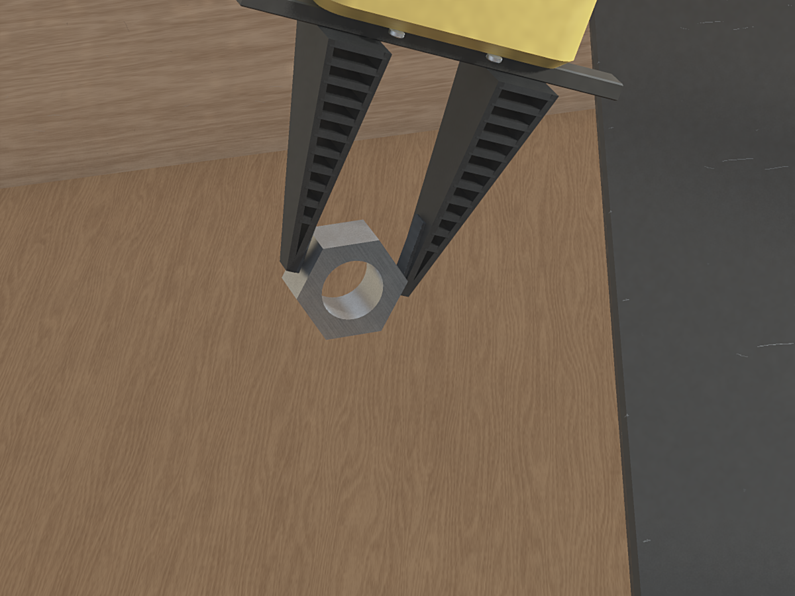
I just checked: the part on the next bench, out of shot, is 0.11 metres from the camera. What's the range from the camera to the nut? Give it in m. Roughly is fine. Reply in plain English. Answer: The nut has a depth from the camera of 0.96 metres.
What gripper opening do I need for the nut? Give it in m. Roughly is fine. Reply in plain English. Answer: The nut has a width of 0.03 metres.
